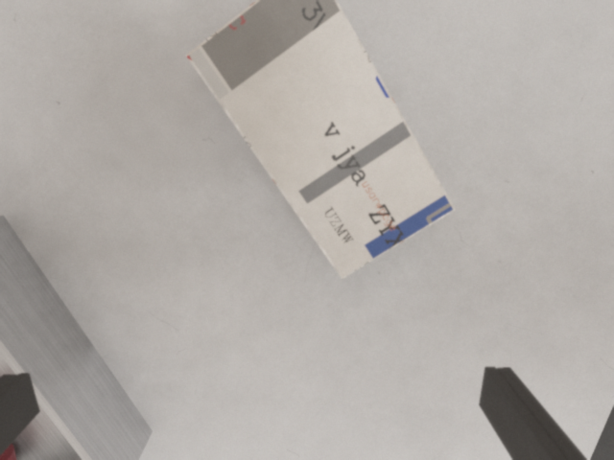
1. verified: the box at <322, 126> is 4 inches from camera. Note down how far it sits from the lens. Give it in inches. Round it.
4 inches
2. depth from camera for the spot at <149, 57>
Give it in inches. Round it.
5 inches
